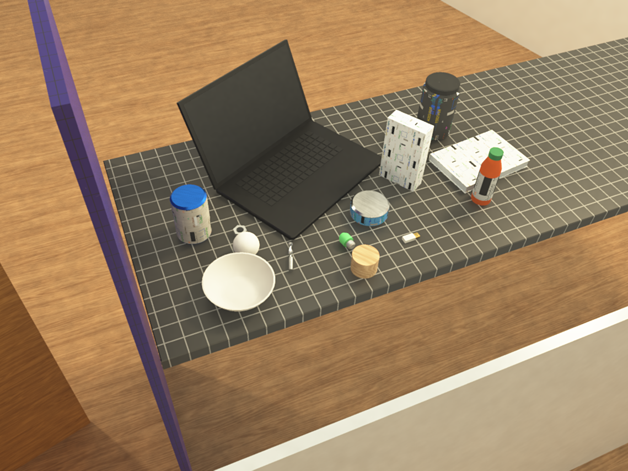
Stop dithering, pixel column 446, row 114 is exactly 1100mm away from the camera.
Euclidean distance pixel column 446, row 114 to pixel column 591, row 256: 1069mm
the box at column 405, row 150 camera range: 1000mm
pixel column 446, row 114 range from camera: 1100mm
